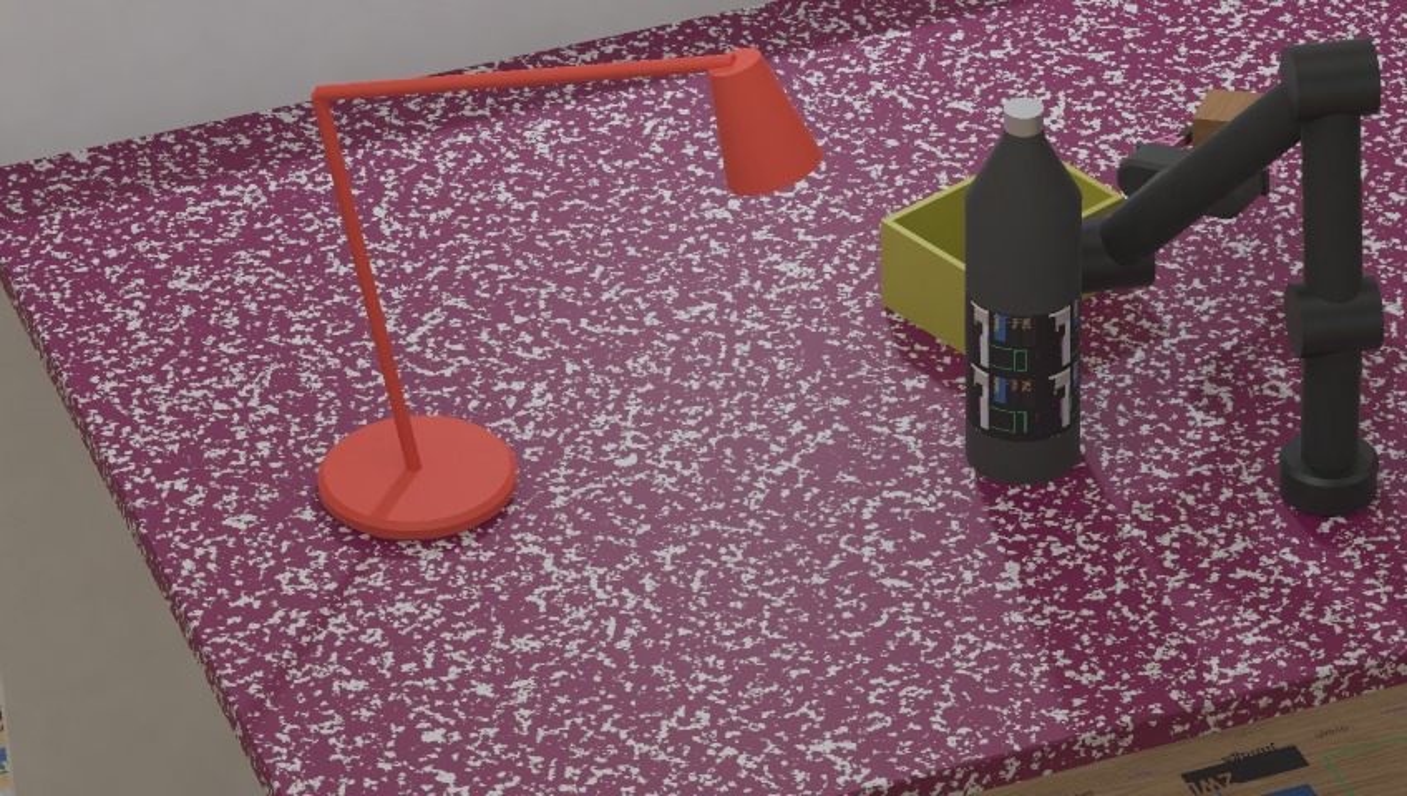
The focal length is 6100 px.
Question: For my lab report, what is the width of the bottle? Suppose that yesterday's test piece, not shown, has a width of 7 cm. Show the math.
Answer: Depth: about 459.0 cm
Endpoints: (966, 291), (1080, 291)
Size in the image = 1080 - 966 = 114 px
Actual size = depth * size in the image / focal length = 459.0 * 114 / 6100 = 8.6 cm
